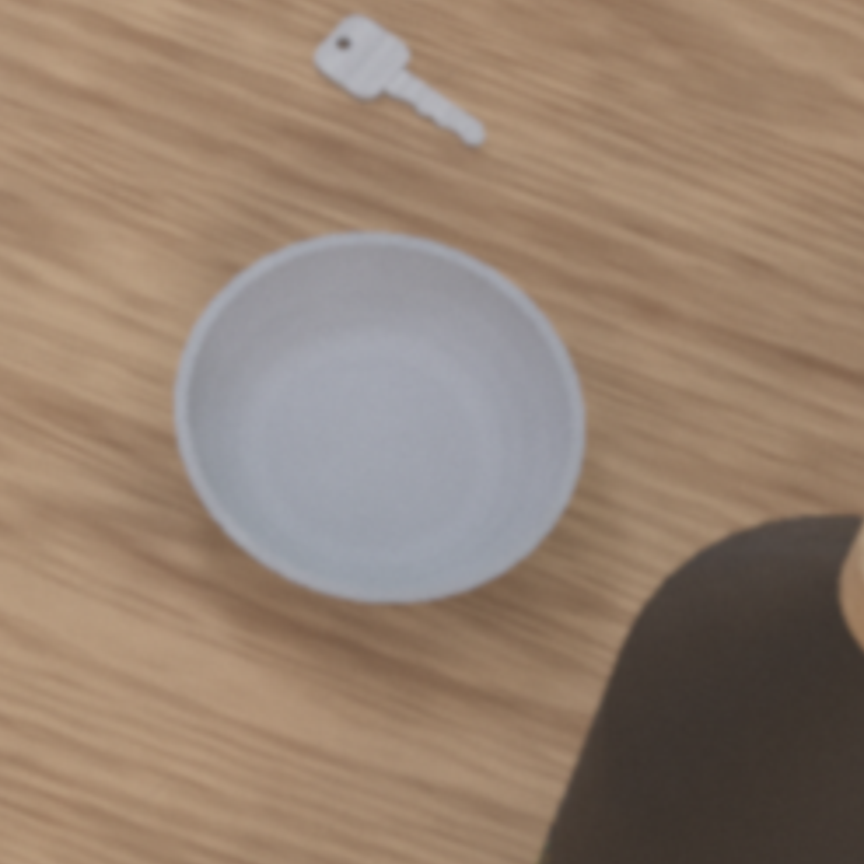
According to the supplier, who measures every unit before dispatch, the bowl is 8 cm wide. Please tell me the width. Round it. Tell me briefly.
Measured across, the bowl comes to 8 cm.
